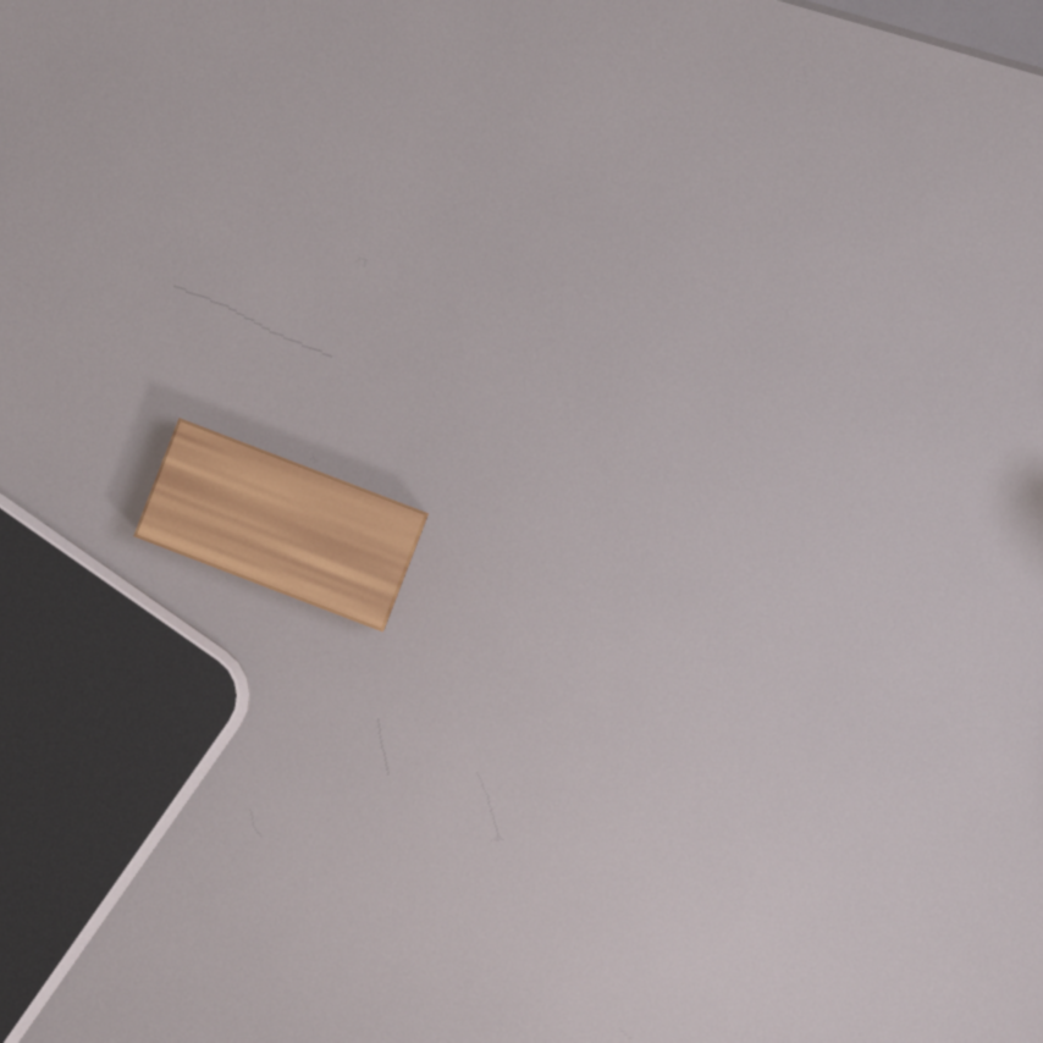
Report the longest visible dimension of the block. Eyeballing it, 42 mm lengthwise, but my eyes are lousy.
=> about 46 mm
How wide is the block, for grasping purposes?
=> about 22 mm
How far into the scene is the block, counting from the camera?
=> about 452 mm
